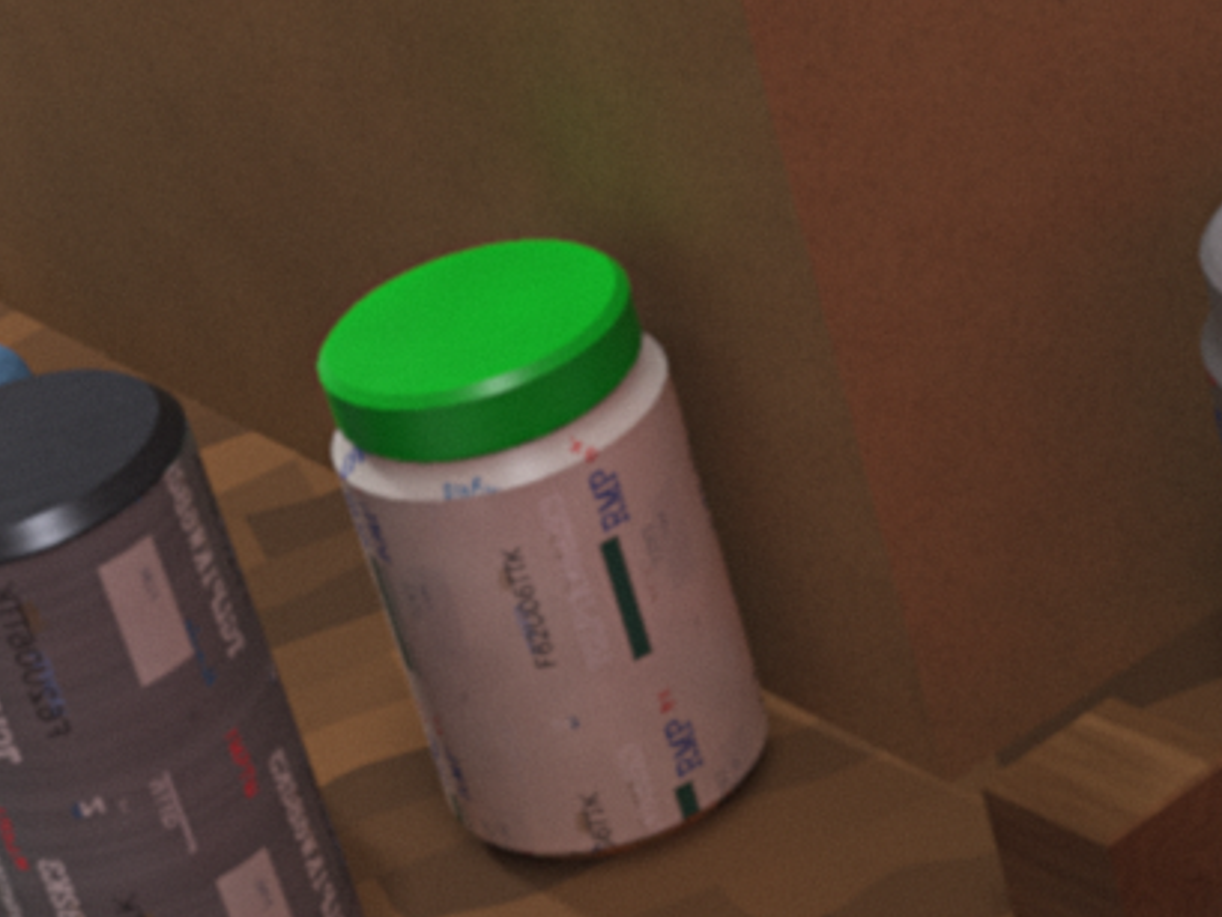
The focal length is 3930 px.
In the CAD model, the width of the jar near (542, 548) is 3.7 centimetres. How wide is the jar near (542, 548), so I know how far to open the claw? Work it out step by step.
Physical size = 3.7 cm (as stated)
There's nothing to calculate: the width is 3.7 cm.
